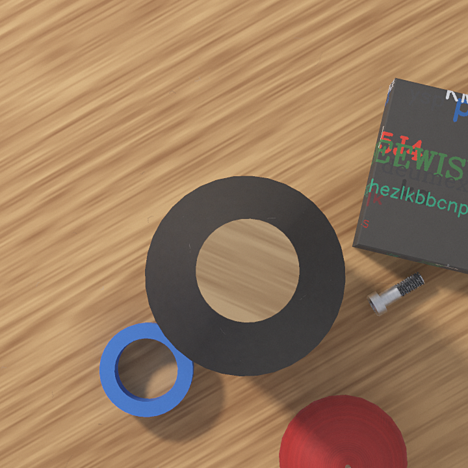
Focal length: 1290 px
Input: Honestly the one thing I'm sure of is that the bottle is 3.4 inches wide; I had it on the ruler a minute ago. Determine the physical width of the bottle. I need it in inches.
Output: I'll go with the given 3.4 inches.
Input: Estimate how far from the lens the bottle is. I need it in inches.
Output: The depth is 17 inches.
